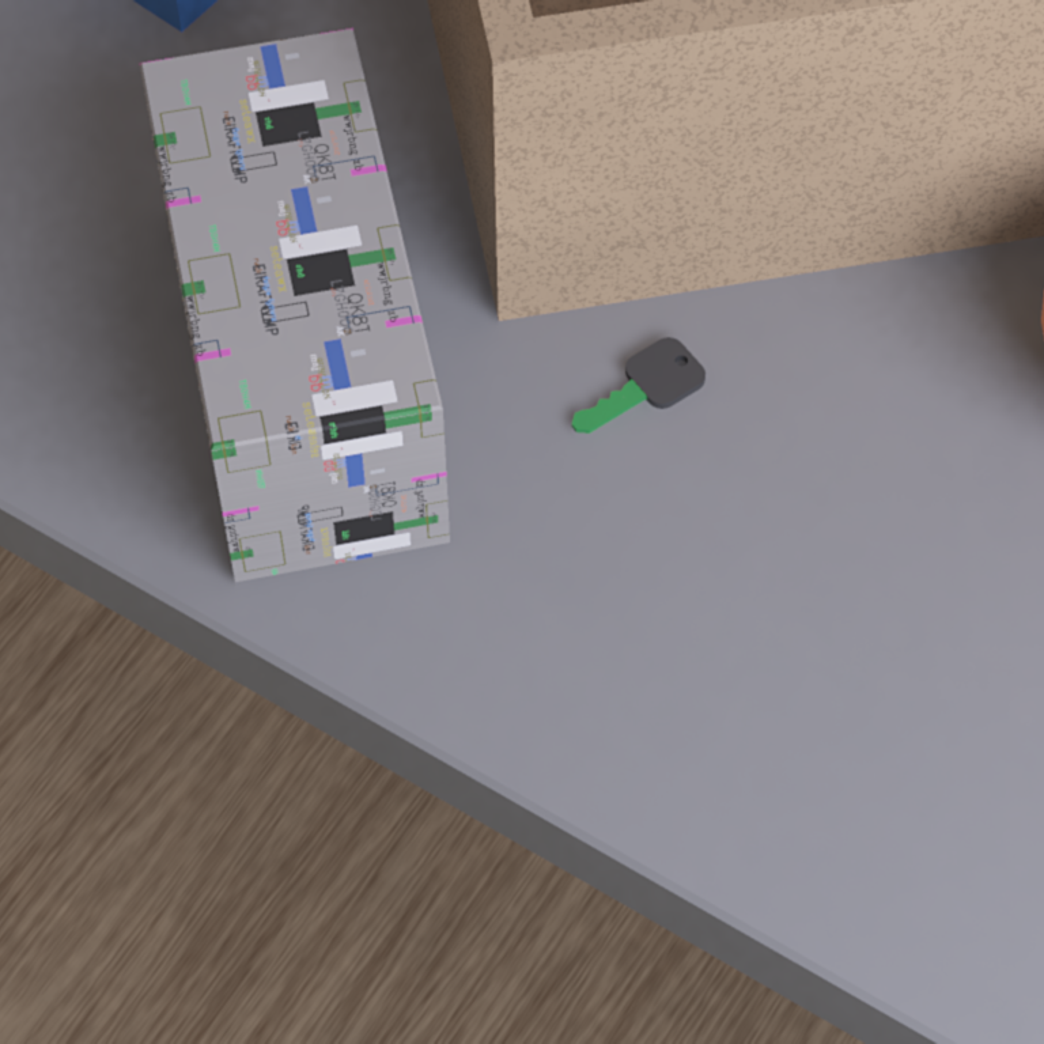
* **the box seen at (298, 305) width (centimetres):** 6
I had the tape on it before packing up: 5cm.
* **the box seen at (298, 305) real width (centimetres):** 5
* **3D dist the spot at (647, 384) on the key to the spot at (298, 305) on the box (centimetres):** 10
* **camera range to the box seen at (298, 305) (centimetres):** 64
